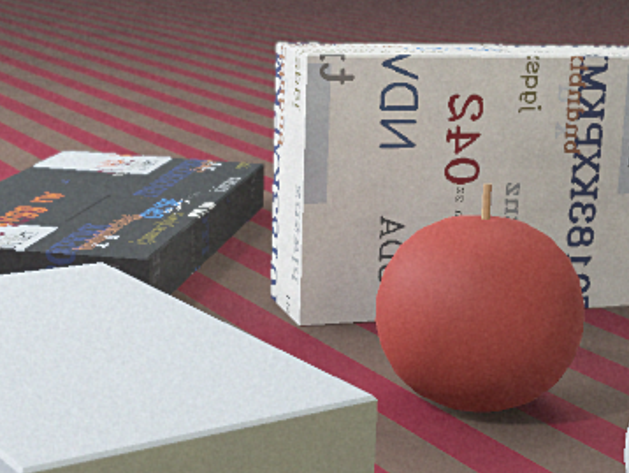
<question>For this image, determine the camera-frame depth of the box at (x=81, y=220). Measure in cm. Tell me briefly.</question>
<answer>54.6 centimetres or so.</answer>
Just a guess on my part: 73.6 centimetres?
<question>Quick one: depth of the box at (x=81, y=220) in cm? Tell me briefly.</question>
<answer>The box at (x=81, y=220) sits about 54.6 centimetres away.</answer>
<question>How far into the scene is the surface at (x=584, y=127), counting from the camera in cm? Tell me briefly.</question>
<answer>It's roughly 50.6 centimetres from the lens.</answer>
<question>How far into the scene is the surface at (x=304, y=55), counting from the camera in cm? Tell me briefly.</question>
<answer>I'd estimate 47.1 centimetres.</answer>
